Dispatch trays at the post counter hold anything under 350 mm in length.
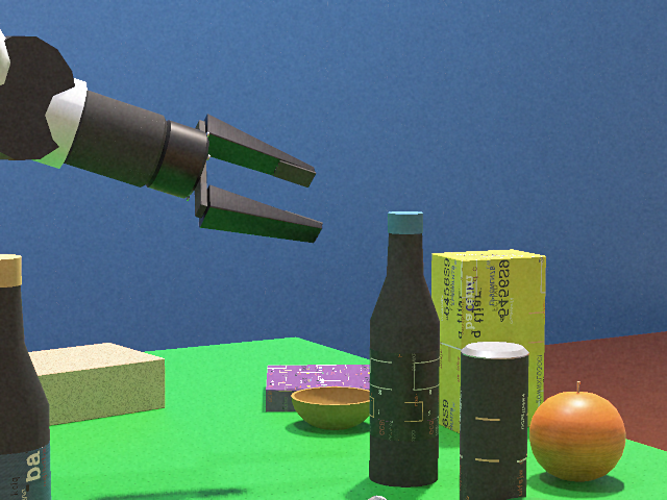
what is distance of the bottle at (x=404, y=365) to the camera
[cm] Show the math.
Physical span ~ 23.3 cm
Edge pixels: (404, 211), (404, 486)
Span in the image = 486 - 211 = 275 px
Focal length ~ 1390 px
Depth = focal length * physical span / span in the image = 1390 * 23.3 / 275 = 117.8 cm
